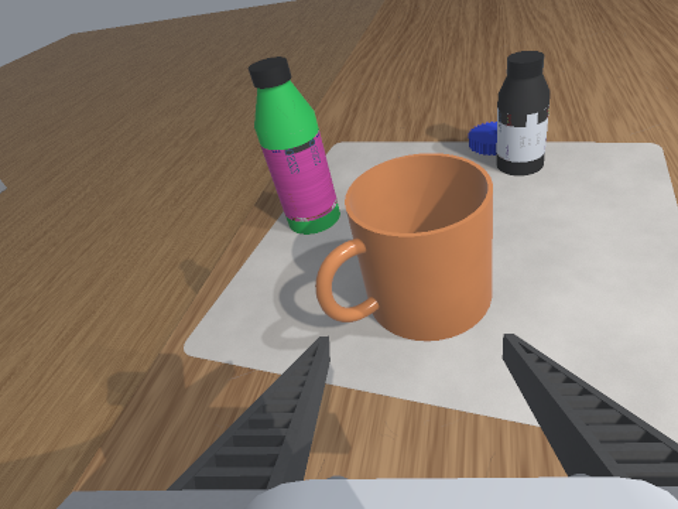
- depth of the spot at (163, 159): 2.197 m.
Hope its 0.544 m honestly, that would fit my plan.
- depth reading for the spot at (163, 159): 2.197 m.
